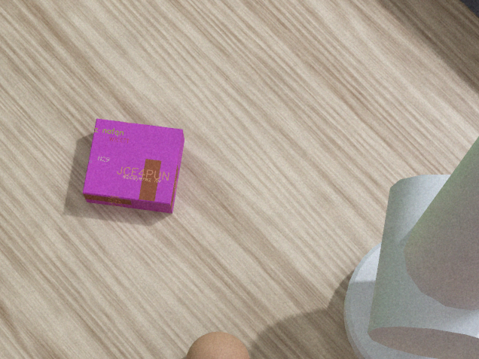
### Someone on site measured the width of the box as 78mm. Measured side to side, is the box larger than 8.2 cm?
nope

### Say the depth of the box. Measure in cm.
about 102.1 cm

